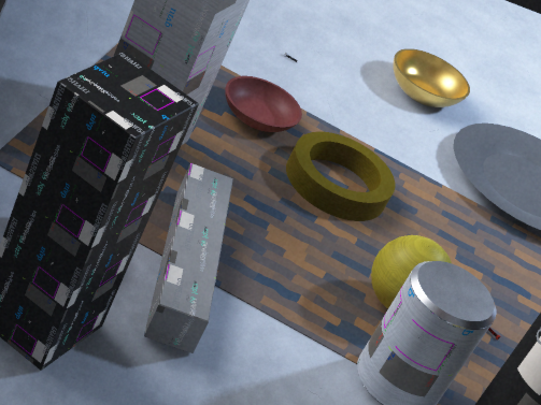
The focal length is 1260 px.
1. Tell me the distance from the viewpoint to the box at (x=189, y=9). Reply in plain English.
The camera depth at the box at (x=189, y=9) is 106.6 centimetres.
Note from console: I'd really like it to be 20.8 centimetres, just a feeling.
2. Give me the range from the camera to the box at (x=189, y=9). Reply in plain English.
Measured from the camera, the box at (x=189, y=9) is 106.6 centimetres away.
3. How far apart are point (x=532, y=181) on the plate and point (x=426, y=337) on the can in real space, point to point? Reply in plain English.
The direct distance between point (x=532, y=181) on the plate and point (x=426, y=337) on the can works out to 47.3 centimetres.
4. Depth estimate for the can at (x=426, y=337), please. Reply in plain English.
Along the camera's viewing axis, the can at (x=426, y=337) is 97.6 centimetres out.
